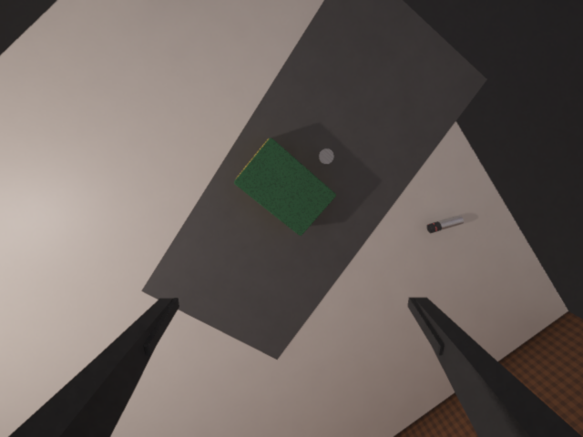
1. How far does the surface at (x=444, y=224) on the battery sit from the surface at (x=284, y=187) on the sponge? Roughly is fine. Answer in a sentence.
In the real scene, the surface at (x=284, y=187) on the sponge and the surface at (x=444, y=224) on the battery are separated by 0.25 m, point to point.
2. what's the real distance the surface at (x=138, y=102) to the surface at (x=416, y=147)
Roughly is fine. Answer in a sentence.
Between the surface at (x=138, y=102) and the surface at (x=416, y=147), the distance is 0.37 m.
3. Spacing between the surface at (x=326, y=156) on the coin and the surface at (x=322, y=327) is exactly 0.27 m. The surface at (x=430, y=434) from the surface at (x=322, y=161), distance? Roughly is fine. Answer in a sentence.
The Euclidean distance from the surface at (x=430, y=434) to the surface at (x=322, y=161) measures 0.53 m.
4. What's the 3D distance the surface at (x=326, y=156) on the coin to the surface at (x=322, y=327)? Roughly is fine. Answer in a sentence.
Going straight from the surface at (x=326, y=156) on the coin to the surface at (x=322, y=327) covers 0.27 m.
